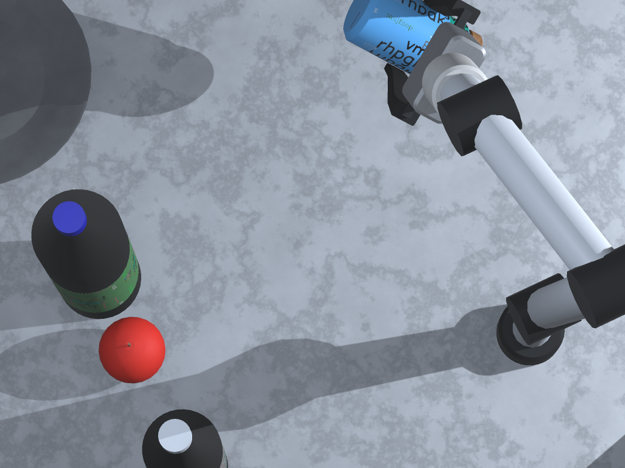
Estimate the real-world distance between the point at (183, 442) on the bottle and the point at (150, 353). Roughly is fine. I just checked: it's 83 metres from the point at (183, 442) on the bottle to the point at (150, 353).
83 metres can't be right. It looks like about 0.3 metres.

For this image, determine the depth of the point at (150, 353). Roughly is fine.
~2.3 metres

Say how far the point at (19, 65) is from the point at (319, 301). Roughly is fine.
~0.4 metres

